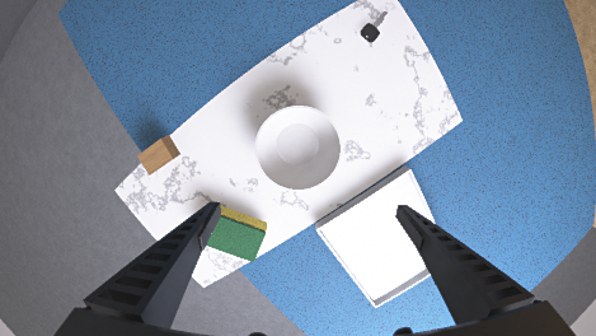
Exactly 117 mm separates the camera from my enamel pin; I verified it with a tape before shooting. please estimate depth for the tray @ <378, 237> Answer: 426 mm from the camera.
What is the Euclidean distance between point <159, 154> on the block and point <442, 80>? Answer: 430 mm
